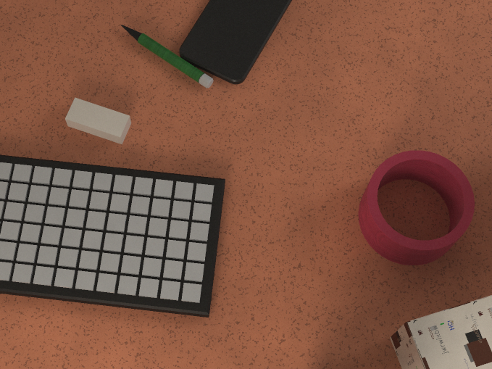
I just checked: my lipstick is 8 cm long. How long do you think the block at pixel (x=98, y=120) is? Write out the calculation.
Distance ≈ 79.5 cm
Edge pixels: (69, 111), (127, 130)
Size in pixels = sqrt((127 - 69)^2 + (130 - 111)^2) = 61 px
Focal length ≈ 840 px
Actual size = distance * size in pixels / focal length = 79.5 * 61 / 840 = 5.8 cm
